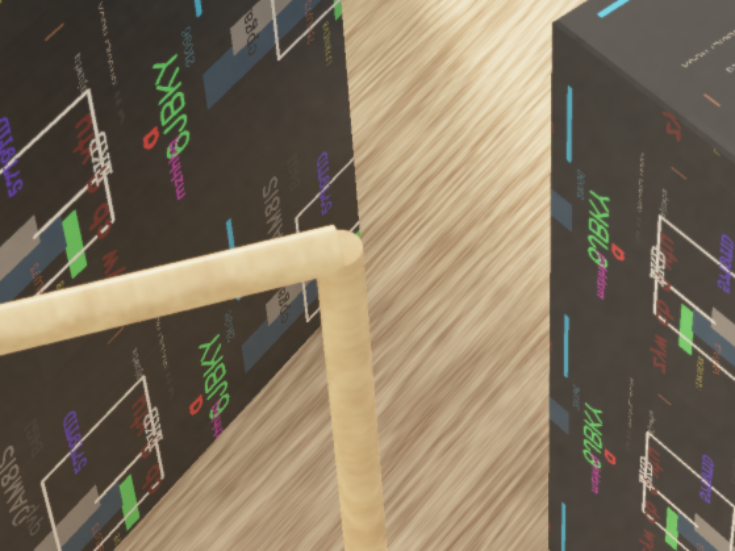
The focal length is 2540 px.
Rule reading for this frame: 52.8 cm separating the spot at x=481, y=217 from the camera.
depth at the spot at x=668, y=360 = 39.5 cm.
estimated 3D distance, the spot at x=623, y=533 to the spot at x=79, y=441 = 9.7 cm.
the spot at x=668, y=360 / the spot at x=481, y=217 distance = 13.7 cm.
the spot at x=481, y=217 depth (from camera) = 52.8 cm.
